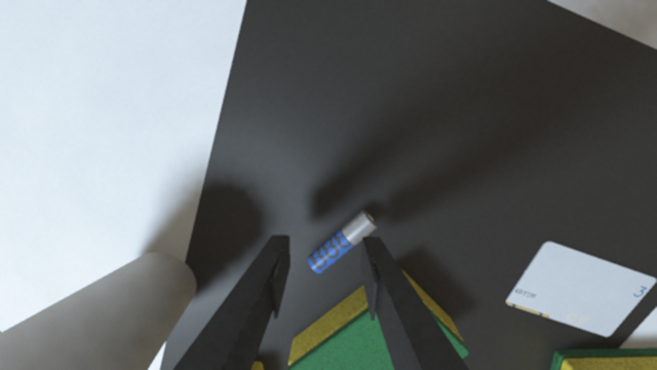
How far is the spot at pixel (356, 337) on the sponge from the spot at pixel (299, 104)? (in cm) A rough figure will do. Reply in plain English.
As the crow flies, the spot at pixel (356, 337) on the sponge to the spot at pixel (299, 104) is 15 centimetres.
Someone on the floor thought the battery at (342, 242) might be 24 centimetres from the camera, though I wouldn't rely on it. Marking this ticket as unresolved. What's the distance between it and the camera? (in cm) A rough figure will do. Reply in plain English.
The z-distance from the camera to the battery at (342, 242) is 15 centimetres.
